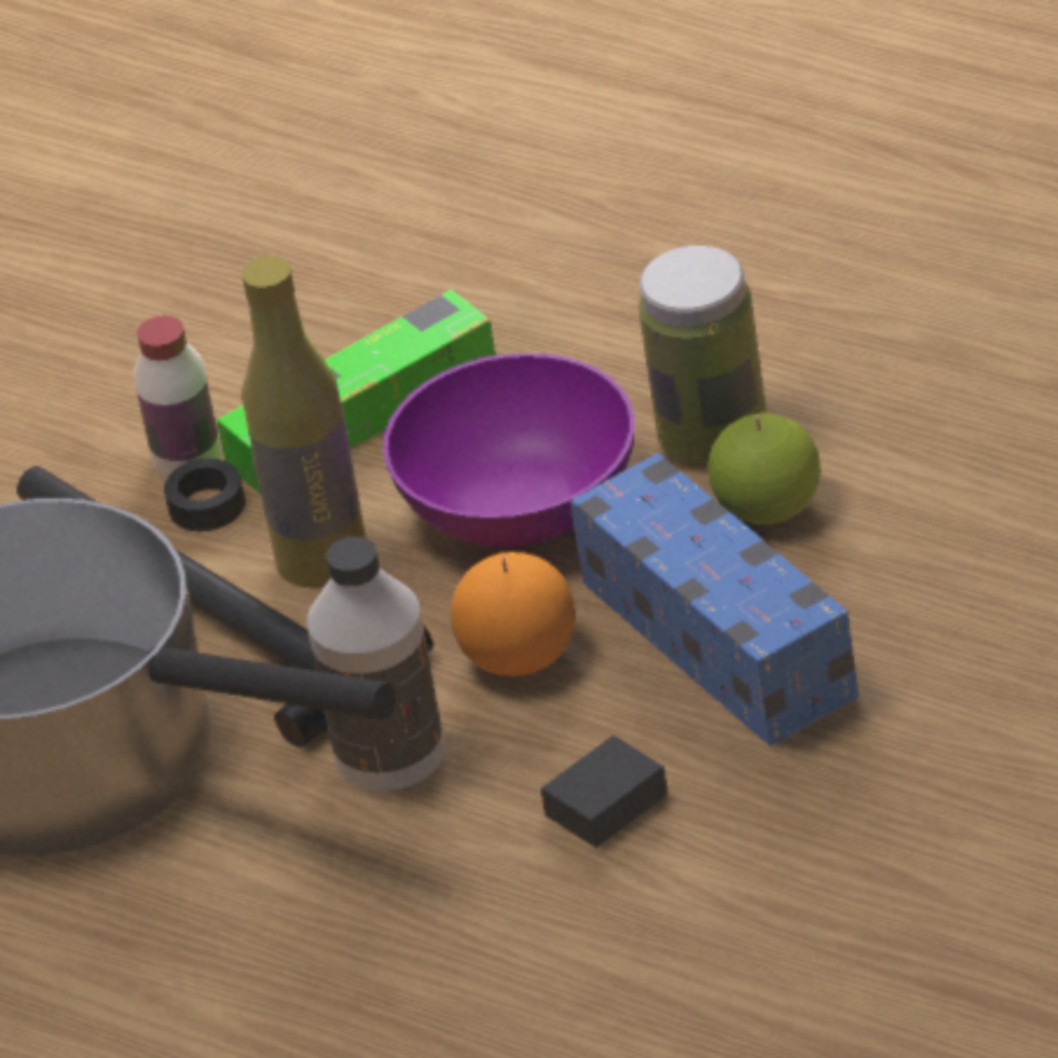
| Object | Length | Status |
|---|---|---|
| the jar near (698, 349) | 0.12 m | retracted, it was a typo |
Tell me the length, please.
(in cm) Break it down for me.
Depth ~ 408.0 cm
Edge pixels: (686, 246), (714, 441)
Size in the image = sqrt((714 - 686)**2 + (441 - 246)**2) = 197 px
Focal length ~ 6520 px
Real size = depth * size in the image / focal length = 408.0 * 197 / 6520 = 12.3 cm
